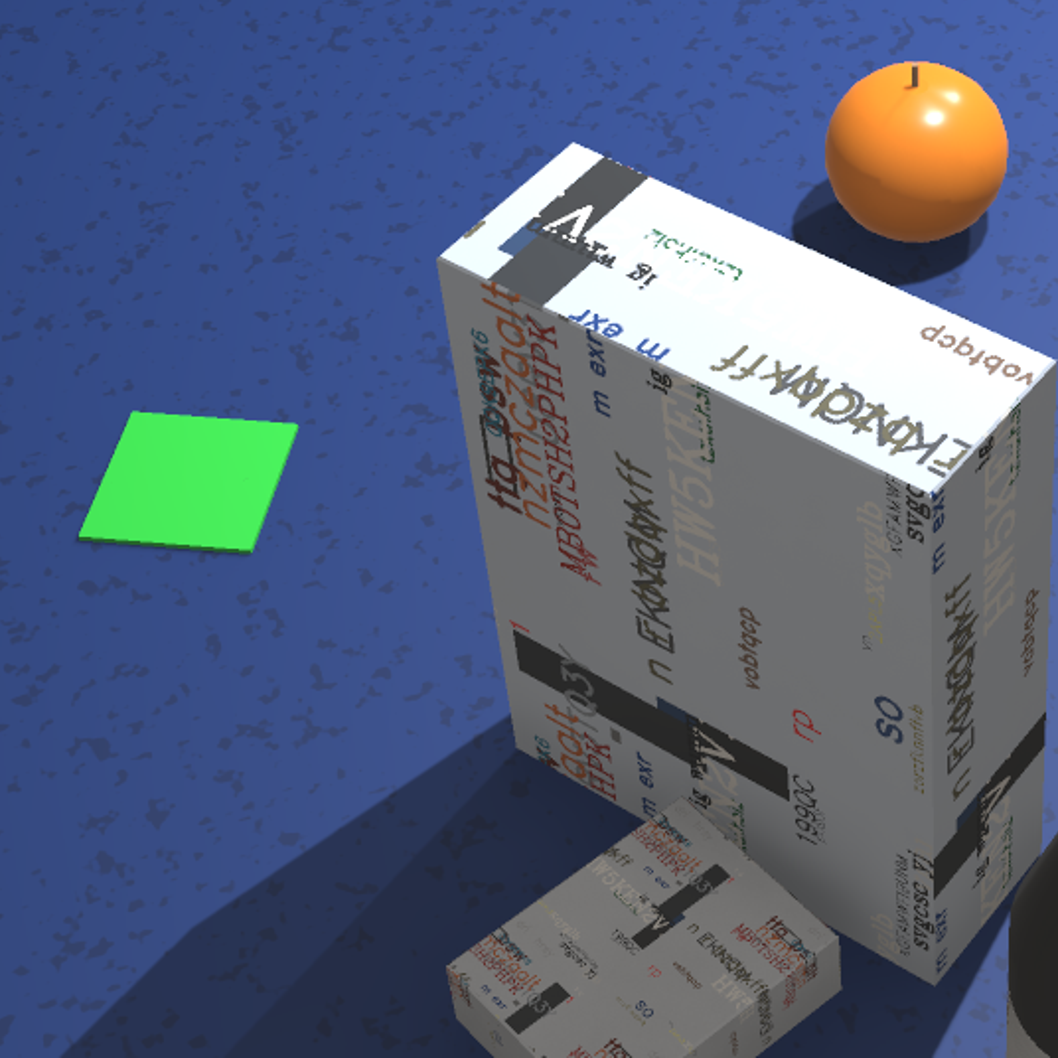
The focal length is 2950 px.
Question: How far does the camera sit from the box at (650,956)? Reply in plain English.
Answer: The box at (650,956) sits 85.8 cm from the camera.

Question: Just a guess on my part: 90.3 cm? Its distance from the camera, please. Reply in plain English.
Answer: Measured from the camera, the box at (650,956) is 85.8 cm away.

